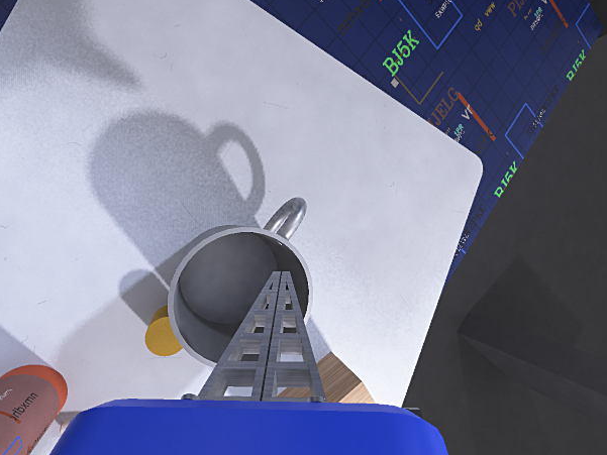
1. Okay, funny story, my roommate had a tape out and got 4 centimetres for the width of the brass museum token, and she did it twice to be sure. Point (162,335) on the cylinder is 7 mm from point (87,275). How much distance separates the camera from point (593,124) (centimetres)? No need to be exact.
172 centimetres.
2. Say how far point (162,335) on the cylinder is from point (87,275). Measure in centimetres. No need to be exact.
About 7 centimetres, going by the photo. Is 7 mm a typo?
